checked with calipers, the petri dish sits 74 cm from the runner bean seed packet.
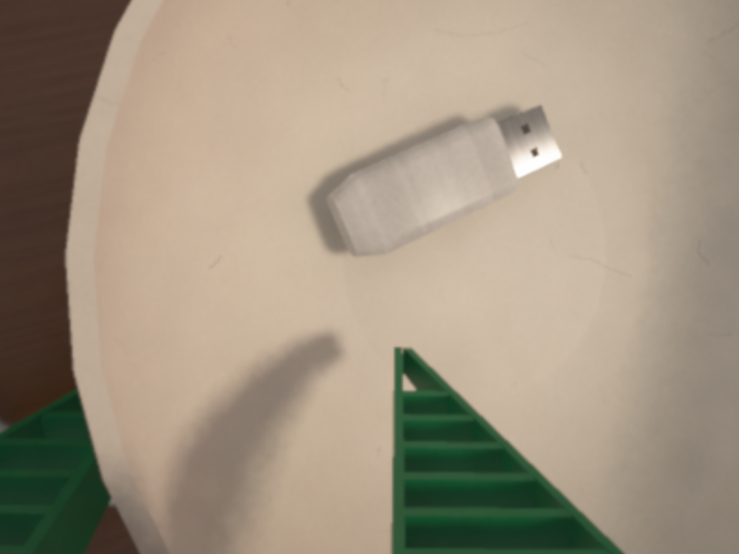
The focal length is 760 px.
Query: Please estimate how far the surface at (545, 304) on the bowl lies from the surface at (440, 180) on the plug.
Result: 4 cm
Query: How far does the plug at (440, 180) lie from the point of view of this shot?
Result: 15 cm
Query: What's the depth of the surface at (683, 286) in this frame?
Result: 17 cm
